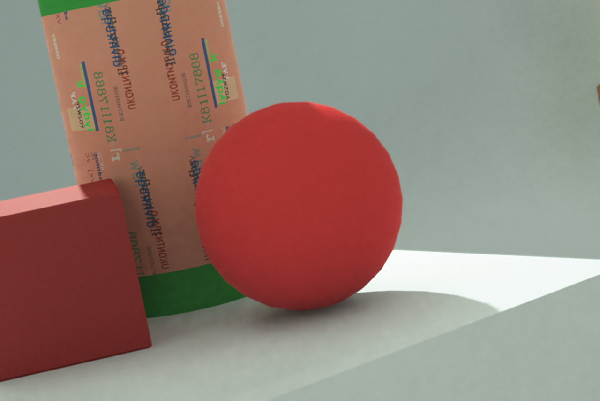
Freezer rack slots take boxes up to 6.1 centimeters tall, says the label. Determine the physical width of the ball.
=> 6.5 centimeters
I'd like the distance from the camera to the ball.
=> 44 centimeters
